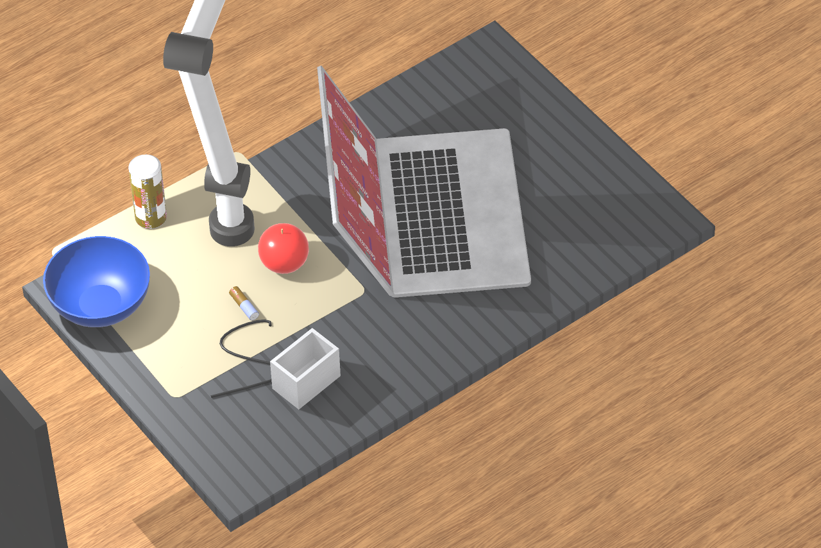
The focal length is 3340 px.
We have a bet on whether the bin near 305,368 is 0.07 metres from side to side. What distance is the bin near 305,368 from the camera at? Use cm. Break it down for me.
True size ≈ 11.8 cm
Opposite edges: (276, 391), (334, 345)
Size in pixels = √((334 − 276)² + (391 − 345)²) = 74 px
Depth = focal length × true size ÷ size in pixels = 3340 × 11.8 ÷ 74 = 532.6 cm
